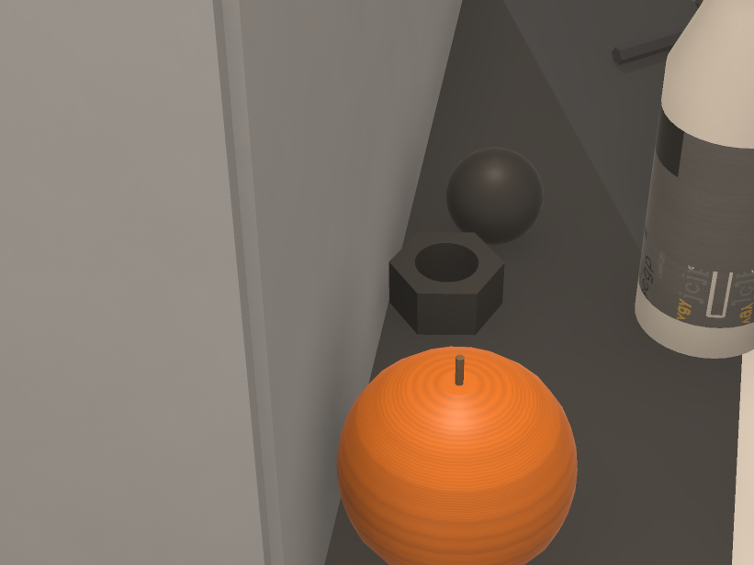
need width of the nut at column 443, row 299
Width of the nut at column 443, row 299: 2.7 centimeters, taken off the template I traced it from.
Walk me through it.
True span = 2.7 cm (as stated)
No estimate is needed, so the answer is 2.7 cm.
